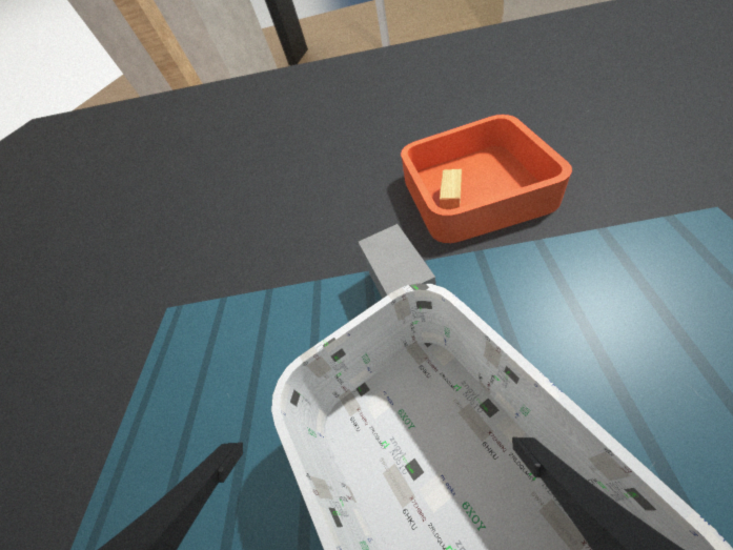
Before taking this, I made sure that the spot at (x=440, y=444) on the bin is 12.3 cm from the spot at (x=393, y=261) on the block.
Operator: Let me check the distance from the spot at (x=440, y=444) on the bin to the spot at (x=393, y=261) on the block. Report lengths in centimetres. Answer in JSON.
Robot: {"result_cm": 12.3}
